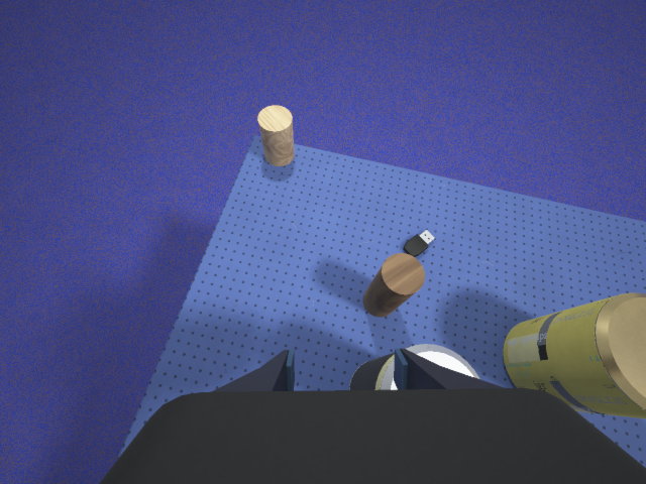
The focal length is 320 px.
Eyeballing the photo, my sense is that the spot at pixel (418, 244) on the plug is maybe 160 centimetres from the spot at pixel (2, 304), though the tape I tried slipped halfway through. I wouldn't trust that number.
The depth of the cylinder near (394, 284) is 22.5 centimetres.
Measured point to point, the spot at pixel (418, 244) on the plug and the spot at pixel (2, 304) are 134.3 centimetres apart.
